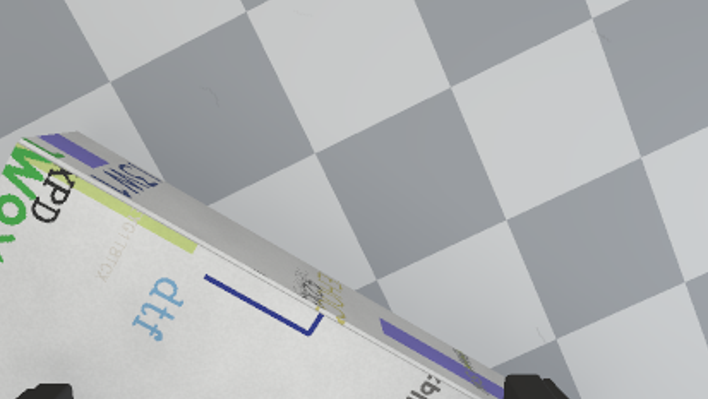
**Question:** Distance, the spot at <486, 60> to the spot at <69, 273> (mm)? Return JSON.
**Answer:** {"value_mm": 119}

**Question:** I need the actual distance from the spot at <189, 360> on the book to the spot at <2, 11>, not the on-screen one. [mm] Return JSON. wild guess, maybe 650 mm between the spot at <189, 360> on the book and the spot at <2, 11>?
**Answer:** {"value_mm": 103}

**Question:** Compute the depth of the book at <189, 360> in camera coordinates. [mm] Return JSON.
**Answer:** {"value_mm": 134}

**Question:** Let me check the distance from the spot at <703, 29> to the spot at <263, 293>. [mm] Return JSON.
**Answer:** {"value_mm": 137}

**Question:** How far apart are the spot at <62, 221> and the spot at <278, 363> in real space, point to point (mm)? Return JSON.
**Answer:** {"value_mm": 60}

